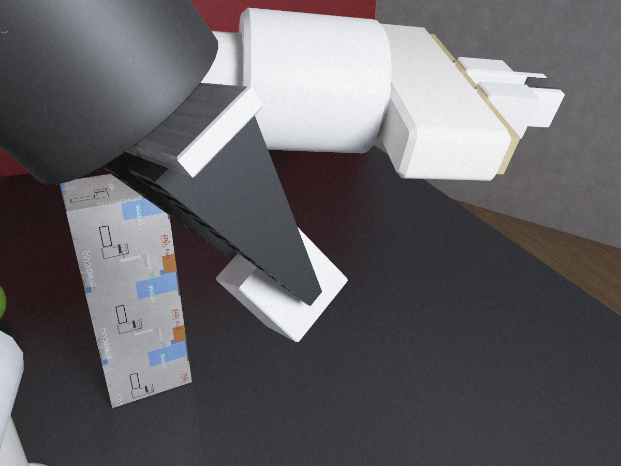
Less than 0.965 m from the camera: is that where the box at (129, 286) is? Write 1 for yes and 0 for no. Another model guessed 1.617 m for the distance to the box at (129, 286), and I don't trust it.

1

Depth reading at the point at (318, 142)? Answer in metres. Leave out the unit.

0.277

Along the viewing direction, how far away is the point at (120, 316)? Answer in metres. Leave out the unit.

0.437

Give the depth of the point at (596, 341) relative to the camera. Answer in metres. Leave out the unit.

0.556

